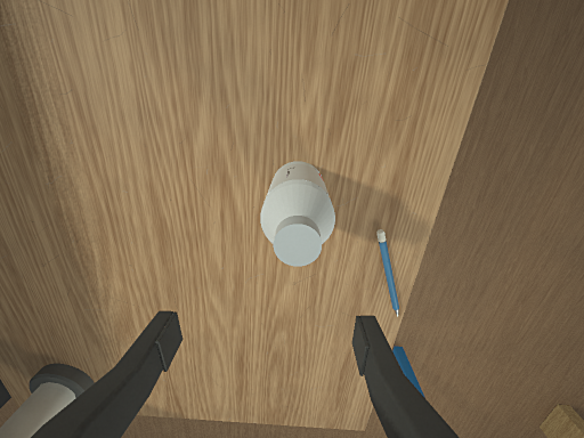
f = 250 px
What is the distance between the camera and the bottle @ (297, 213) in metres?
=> about 0.16 m
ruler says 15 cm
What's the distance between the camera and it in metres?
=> 0.15 m
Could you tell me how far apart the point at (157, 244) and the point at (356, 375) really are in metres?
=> about 0.333 m
